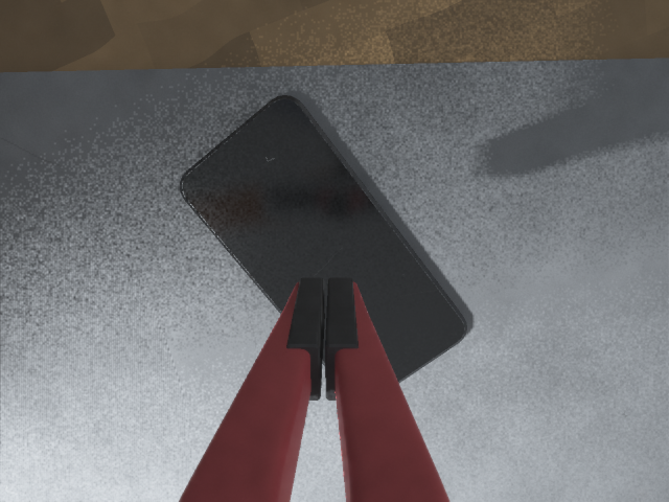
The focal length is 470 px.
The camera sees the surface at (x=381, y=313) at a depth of 241 mm.
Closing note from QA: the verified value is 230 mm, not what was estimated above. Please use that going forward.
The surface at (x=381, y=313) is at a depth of 230 mm.
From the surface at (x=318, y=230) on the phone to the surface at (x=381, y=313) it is 51 mm.
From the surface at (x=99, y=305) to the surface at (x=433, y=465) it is 221 mm.
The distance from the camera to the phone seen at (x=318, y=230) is 221 mm.
